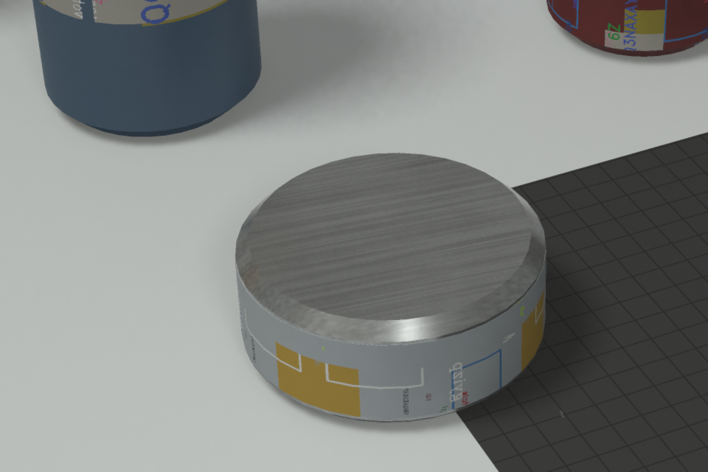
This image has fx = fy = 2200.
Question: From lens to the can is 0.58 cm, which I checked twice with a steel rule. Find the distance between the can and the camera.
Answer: Roughly 0.579 meters. The 0.58 cm figure must have the wrong number or unit.

